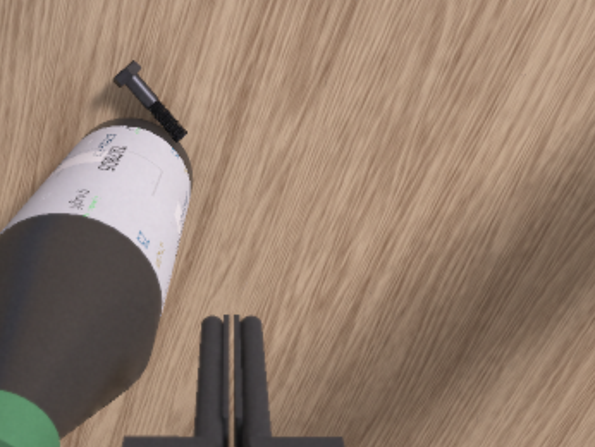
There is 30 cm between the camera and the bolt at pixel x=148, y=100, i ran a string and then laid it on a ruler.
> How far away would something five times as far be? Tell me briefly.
Going by the figure you gave, it's 150 cm.
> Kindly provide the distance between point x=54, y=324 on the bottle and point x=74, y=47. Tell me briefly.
Between point x=54, y=324 on the bottle and point x=74, y=47, the distance is 18 cm.
